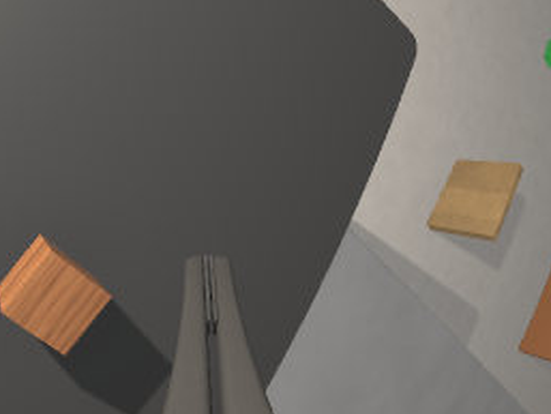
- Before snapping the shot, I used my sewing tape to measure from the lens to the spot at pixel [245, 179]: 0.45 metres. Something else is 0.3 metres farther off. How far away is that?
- It works out to 0.75 metres.
